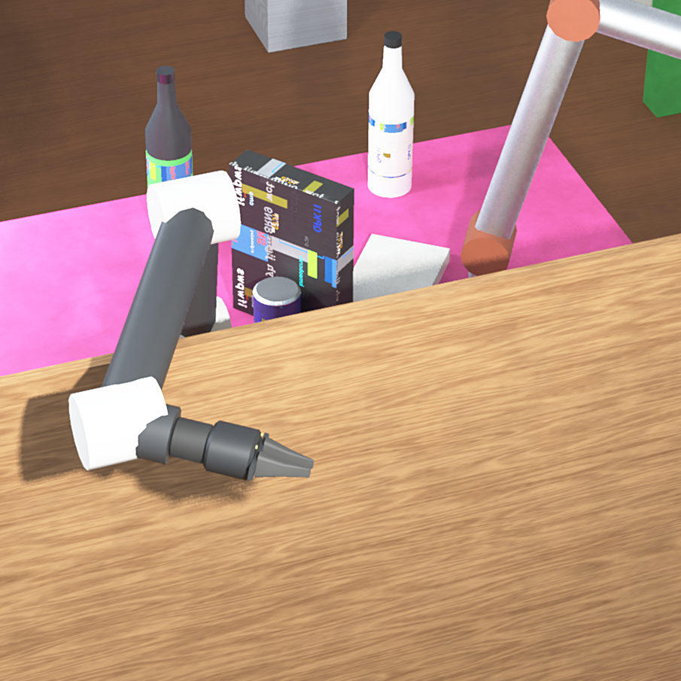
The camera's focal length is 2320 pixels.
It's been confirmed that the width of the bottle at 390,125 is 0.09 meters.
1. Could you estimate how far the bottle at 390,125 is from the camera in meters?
4.79 meters
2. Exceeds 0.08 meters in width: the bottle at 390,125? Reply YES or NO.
YES
